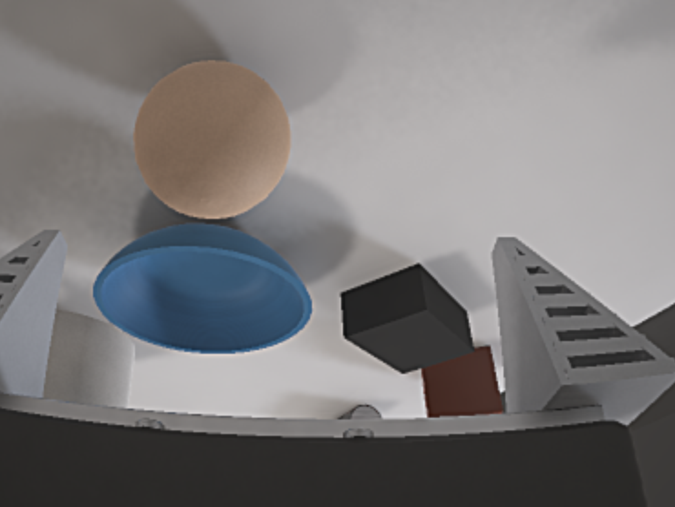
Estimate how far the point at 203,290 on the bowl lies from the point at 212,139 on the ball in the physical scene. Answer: 12 cm
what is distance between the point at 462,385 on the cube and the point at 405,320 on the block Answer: 9.4 cm
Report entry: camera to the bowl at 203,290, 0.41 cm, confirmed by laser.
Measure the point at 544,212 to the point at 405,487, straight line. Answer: 15.1 cm
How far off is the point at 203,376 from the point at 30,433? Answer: 24.1 cm
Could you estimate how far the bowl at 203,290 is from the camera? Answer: It looks closer to 22.6 cm, so I'd double-check that 0.41 cm.
